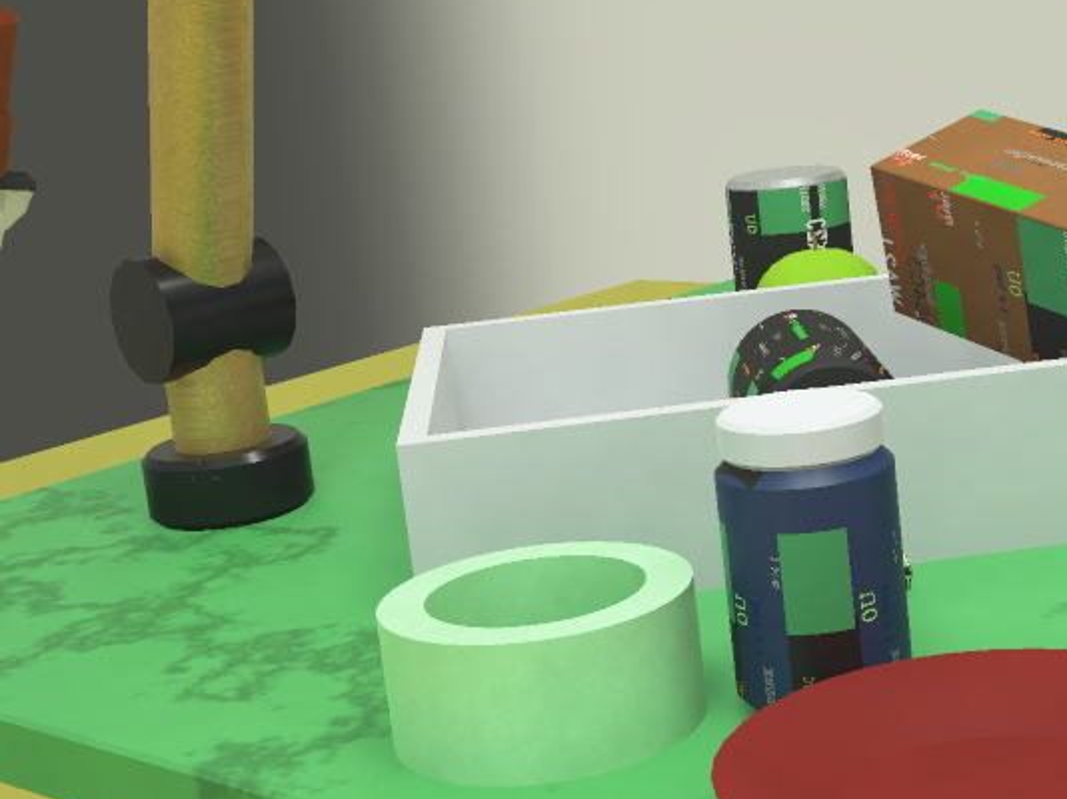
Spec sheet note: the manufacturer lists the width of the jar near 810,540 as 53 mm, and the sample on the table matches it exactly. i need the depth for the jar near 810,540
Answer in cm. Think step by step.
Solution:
Physical size ≈ 5.3 cm, as given
Opposite edges: (724, 555), (899, 537)
Size in the image = sqrt((899 - 724)^2 + (555 - 537)^2) = 176 px
Focal length ≈ 2120 px
Depth = focal length * physical size / size in the image = 2120 * 5.3 / 176 = 63.8 cm
